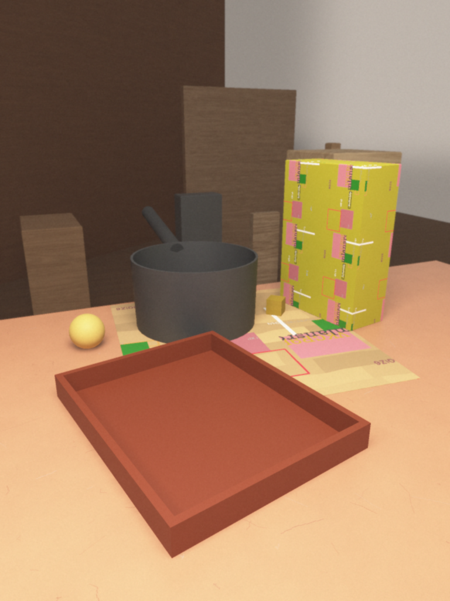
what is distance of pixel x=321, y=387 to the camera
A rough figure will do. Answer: 49 cm
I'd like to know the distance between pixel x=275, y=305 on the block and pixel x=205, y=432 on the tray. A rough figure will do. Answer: 30 cm
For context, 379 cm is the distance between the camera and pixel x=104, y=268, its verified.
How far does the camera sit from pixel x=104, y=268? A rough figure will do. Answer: 379 cm
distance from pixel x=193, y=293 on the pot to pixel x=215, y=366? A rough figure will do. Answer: 9 cm
